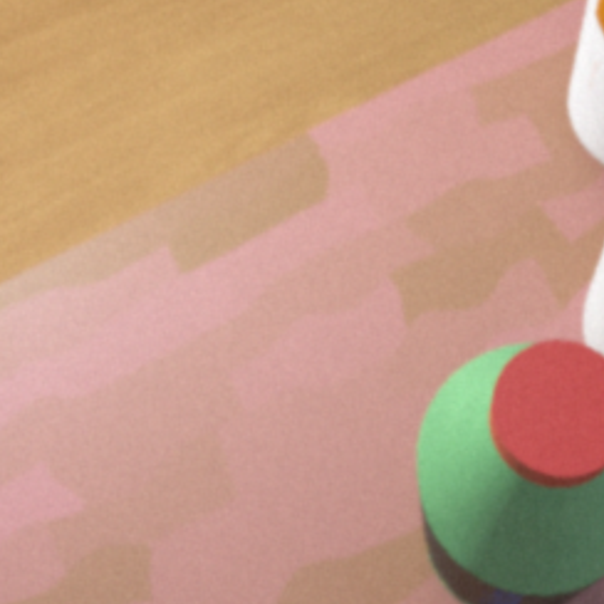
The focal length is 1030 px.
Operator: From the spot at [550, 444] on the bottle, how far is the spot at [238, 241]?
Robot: Around 24.6 cm
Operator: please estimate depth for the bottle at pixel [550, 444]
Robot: Around 21.5 cm
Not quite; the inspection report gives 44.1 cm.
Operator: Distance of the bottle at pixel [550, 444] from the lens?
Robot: 44.1 cm
